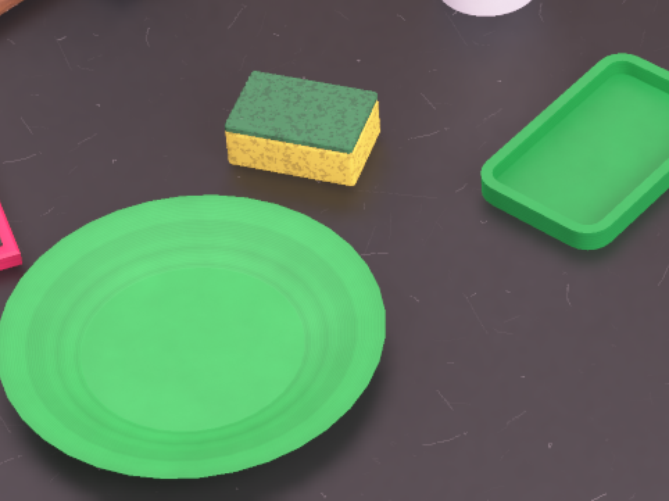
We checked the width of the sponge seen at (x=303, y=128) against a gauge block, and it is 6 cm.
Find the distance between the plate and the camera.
191 cm.
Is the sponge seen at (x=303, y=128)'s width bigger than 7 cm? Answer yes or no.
No.
